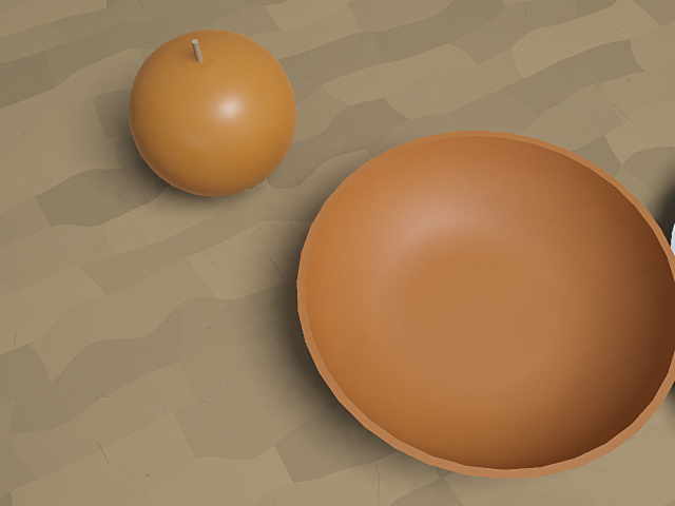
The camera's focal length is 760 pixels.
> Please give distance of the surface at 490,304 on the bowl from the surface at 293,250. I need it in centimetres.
approx 8.7 centimeters
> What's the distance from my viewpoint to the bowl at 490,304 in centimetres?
I'd estimate 31.1 centimeters.
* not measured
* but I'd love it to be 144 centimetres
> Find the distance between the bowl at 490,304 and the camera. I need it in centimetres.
Roughly 31.1 centimeters from the viewpoint.
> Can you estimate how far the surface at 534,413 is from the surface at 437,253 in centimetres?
About 7.7 centimeters.
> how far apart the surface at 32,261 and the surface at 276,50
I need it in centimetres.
Somewhere around 15.8 centimeters.
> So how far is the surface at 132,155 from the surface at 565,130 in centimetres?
About 20.4 centimeters, straight-line.
